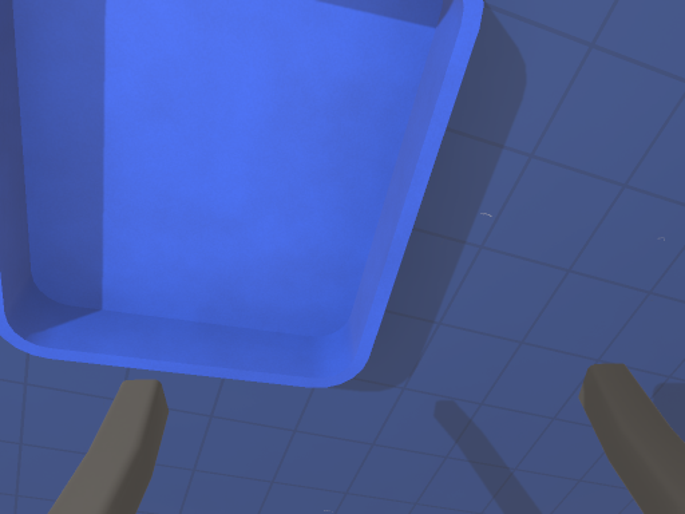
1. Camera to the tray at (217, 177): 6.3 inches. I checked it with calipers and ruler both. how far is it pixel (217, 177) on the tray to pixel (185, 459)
4.8 inches
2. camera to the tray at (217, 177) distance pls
6.3 inches
